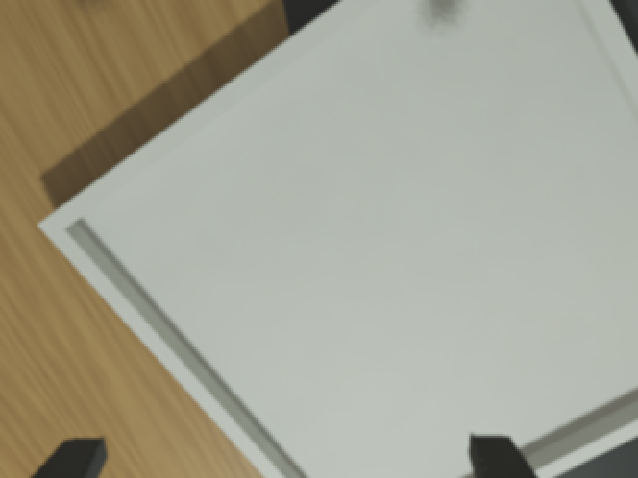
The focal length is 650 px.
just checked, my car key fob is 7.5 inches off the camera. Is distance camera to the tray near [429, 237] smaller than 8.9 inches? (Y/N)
Y.

